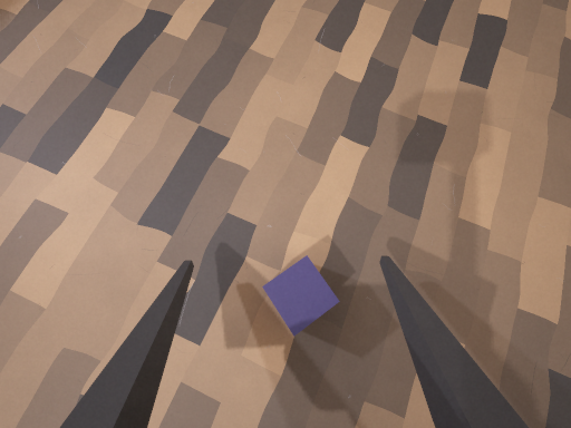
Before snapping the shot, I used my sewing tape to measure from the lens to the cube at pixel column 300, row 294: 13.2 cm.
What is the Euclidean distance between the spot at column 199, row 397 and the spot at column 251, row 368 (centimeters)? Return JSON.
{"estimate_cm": 3.3}

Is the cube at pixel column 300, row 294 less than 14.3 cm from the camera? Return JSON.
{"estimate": true}

